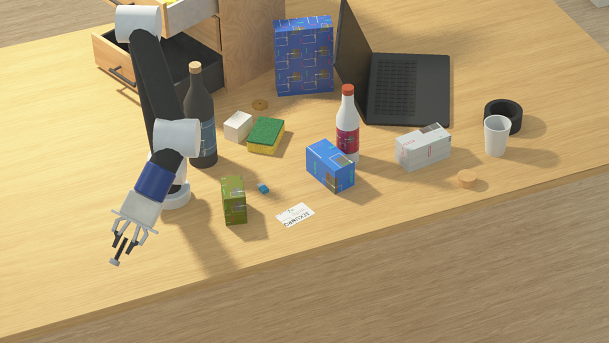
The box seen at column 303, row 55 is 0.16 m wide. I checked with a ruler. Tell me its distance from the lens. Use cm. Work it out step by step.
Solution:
Real span = 16.0 cm (your figure)
Endpoints: (274, 57), (333, 54)
Span in the image = sqrt((333 - 274)^2 + (57 - 54)^2) = 59 px
Focal length ≈ 1260 px
Distance from the camera = focal length * real span / span in the image = 1260 * 16.0 / 59 = 341.7 cm
